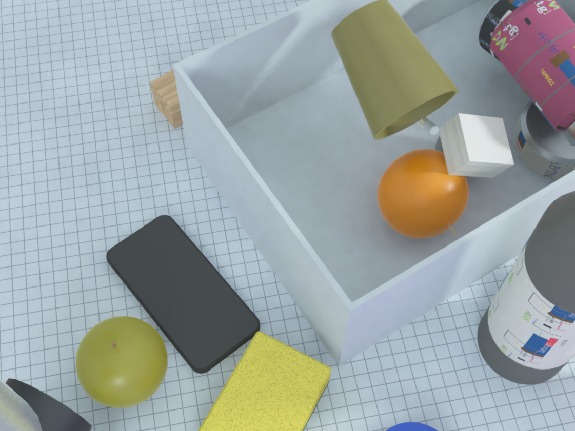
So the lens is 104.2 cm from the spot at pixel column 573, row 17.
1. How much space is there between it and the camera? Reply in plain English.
The camera is separated from the spot at pixel column 573, row 17 by 104.2 cm.
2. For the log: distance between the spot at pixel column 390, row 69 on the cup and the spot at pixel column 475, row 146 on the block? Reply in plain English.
Measured in 3D, the distance from the spot at pixel column 390, row 69 on the cup to the spot at pixel column 475, row 146 on the block is 12.8 cm.
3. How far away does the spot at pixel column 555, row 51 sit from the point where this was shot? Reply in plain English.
The distance from the camera to the spot at pixel column 555, row 51 is 85.9 cm.
